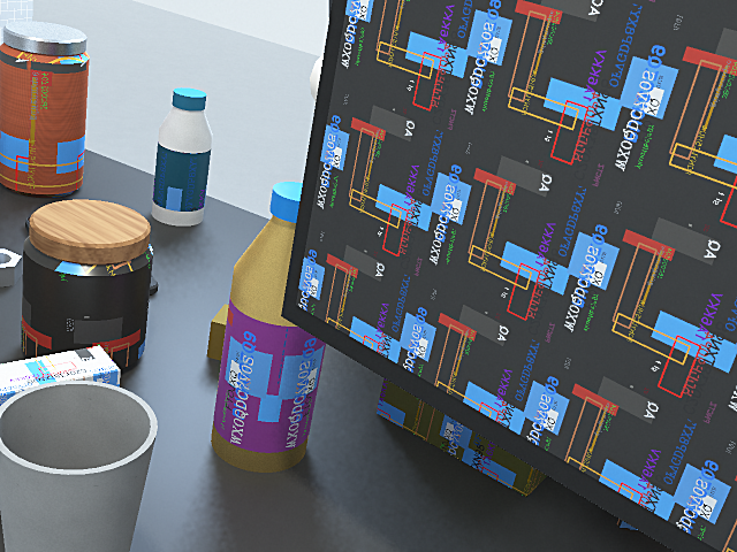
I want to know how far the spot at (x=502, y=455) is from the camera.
57.4 centimeters
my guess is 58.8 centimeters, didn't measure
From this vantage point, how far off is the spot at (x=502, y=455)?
57.4 centimeters
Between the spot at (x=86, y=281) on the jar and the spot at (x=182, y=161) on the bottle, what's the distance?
28.4 centimeters
